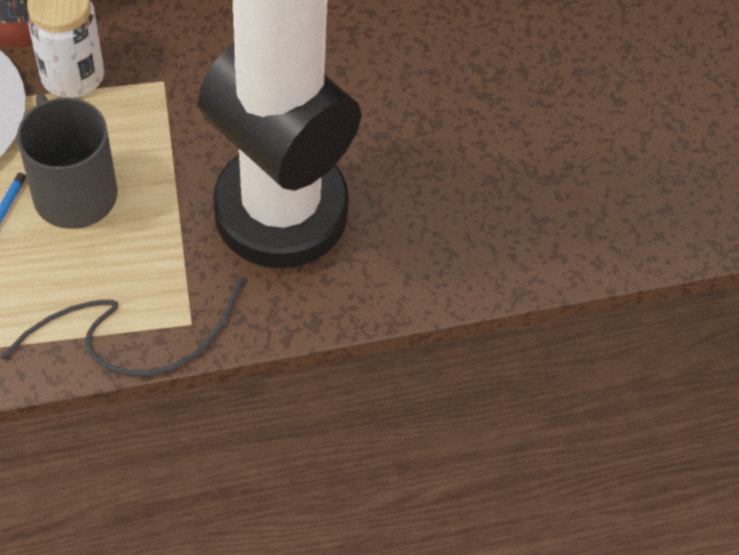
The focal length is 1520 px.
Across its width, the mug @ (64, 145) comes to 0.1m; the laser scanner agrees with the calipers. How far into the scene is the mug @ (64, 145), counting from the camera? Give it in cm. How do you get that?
Physical size ≈ 10.0 cm (as stated)
Endpoints: (24, 167), (110, 152)
Apparent size = √((110 - 24)² + (167 - 152)²) = 87 px
Distance from the camera = focal length · physical size / apparent size = 1520 · 10.0 / 87 = 174.7 cm
